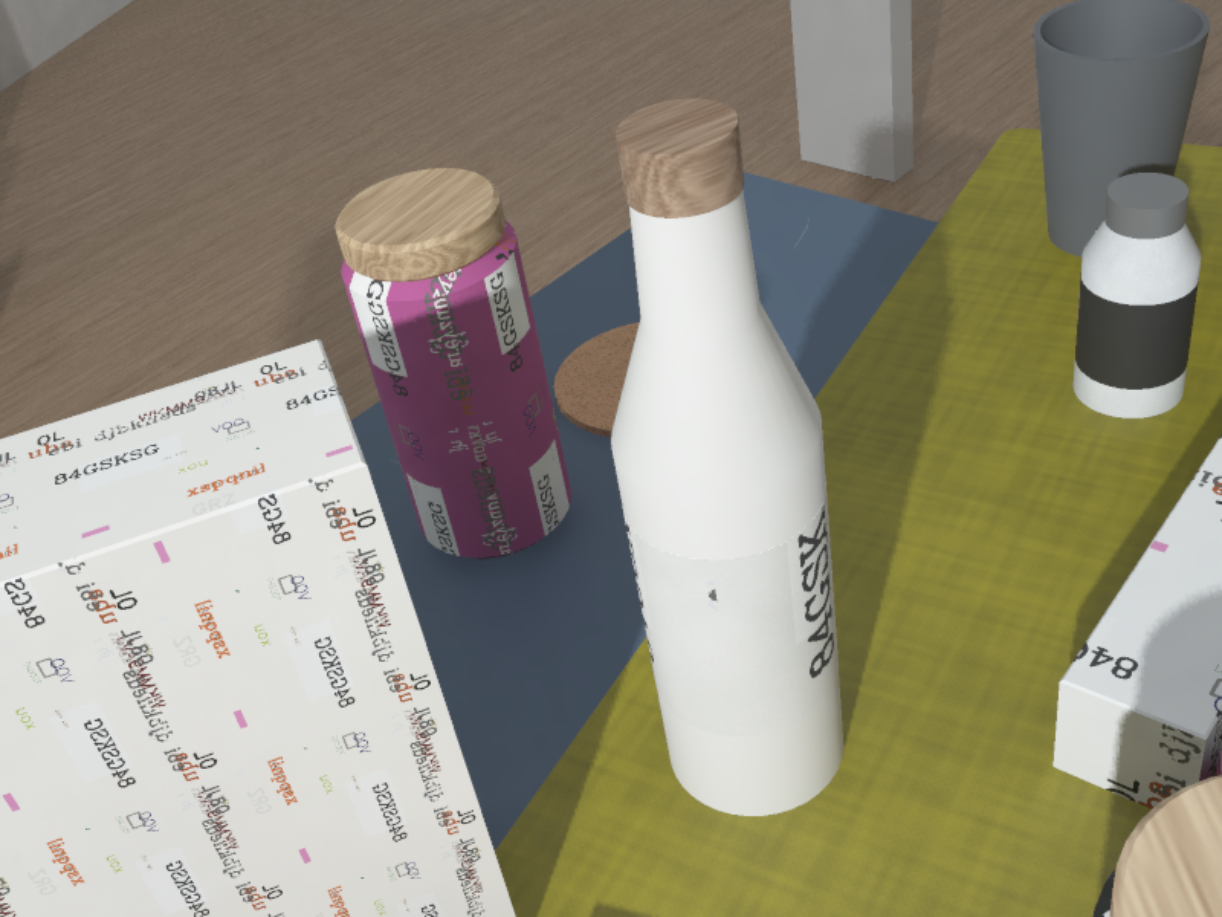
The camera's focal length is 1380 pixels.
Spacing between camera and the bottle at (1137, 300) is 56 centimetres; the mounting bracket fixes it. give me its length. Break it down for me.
Depth = 56.0 cm (given)
Edges: (1128, 418), (1148, 173)
Size in pixels = sqrt((1148 - 1128)^2 + (418 - 173)^2) = 246 px
Actual size = depth * size in pixels / focal length = 56.0 * 246 / 1380 = 10.0 cm
